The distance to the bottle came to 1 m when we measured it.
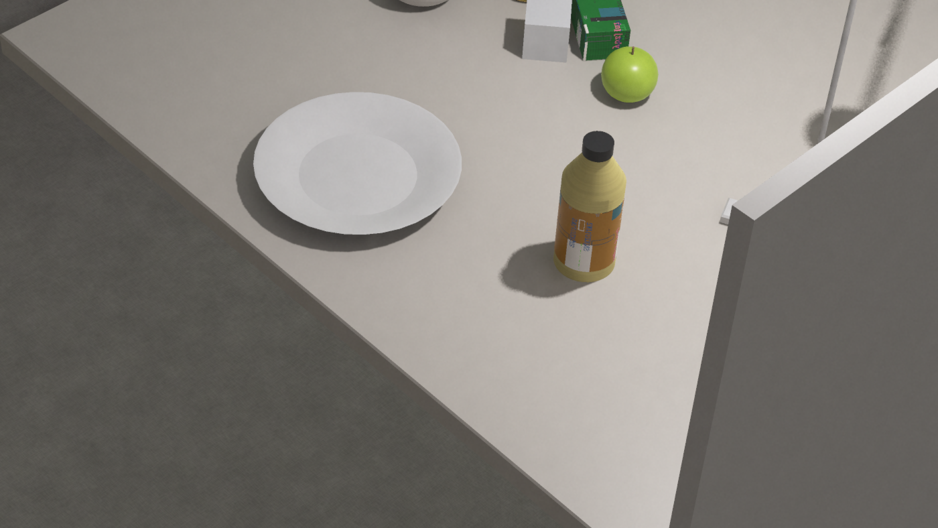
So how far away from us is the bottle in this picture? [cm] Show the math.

Distance from the camera ≈ 100.0 cm (given)
Answer: 100.0 cm
